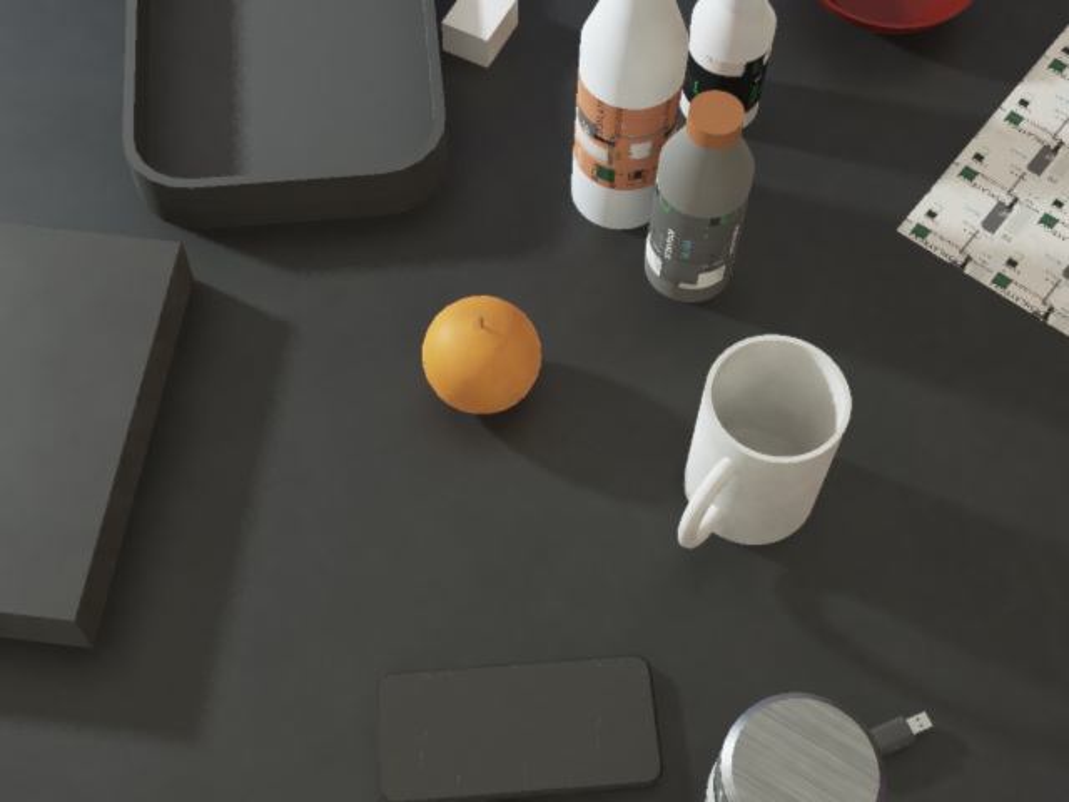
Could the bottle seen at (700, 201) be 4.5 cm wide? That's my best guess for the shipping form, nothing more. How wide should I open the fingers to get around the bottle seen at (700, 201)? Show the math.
Distance from the camera ~ 85.5 cm
Opposite edges: (655, 187), (745, 205)
Span in the image = sqrt((745 - 655)**2 + (205 - 187)**2) = 92 px
Focal length ~ 1530 px
Actual span = distance from the camera * span in the image / focal length = 85.5 * 92 / 1530 = 5.1 cm
